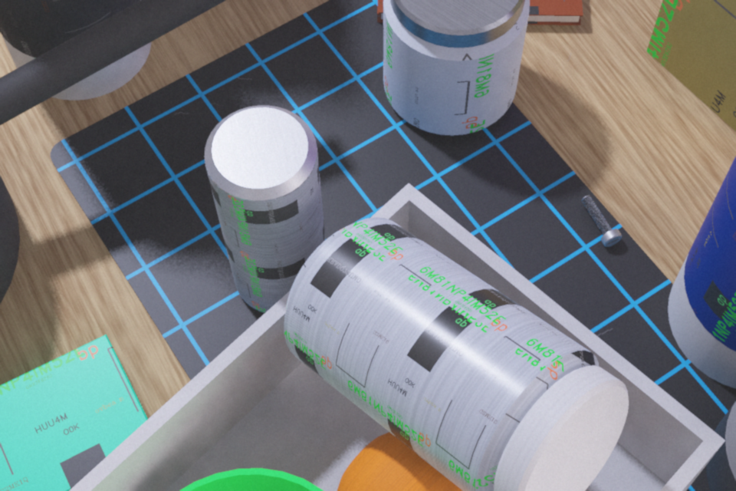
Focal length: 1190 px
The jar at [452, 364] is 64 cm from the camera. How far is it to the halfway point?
32 cm
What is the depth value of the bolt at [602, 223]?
roughly 88 cm
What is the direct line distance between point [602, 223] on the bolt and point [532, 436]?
roughly 30.5 cm
